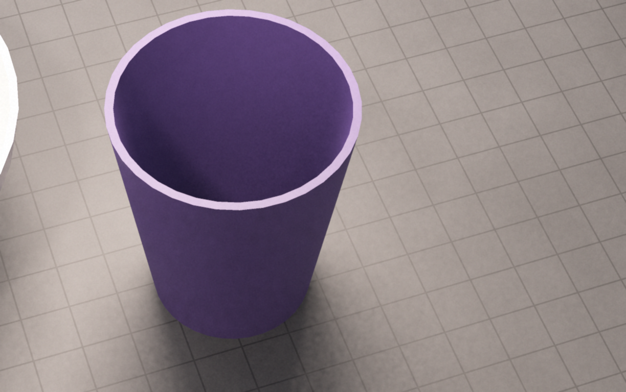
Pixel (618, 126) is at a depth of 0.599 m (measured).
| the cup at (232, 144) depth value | 0.543 m |
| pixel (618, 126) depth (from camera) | 0.599 m |
